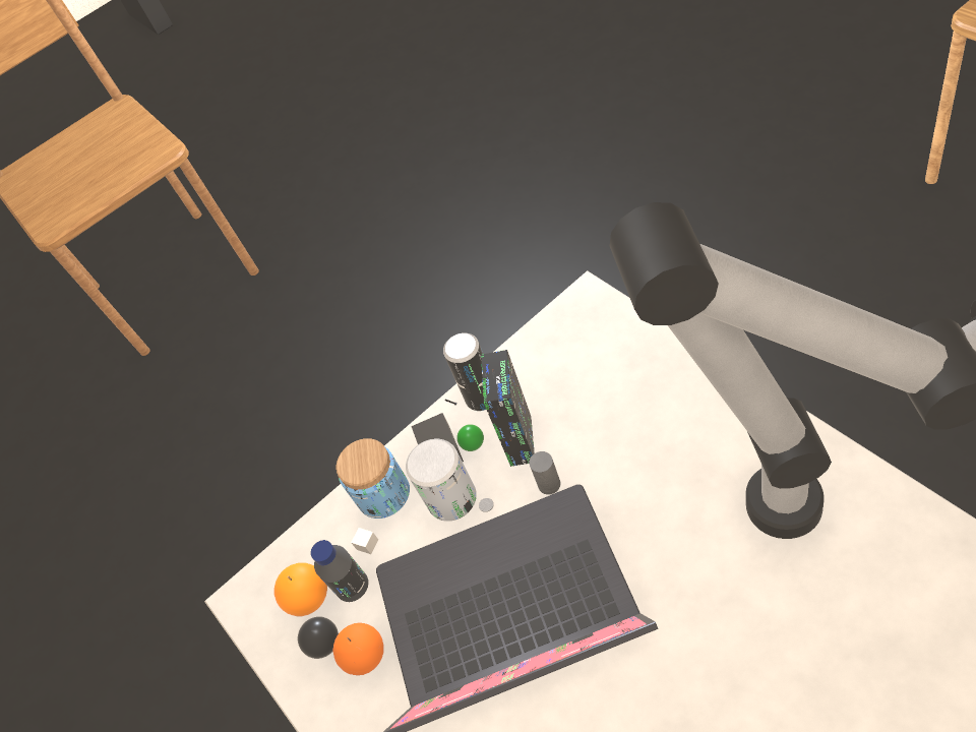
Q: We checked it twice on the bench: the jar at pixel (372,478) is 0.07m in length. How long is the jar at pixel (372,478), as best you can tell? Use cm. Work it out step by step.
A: Real size ≈ 7.0 cm (from the question)
There's nothing to calculate: the length is 7.0 cm.
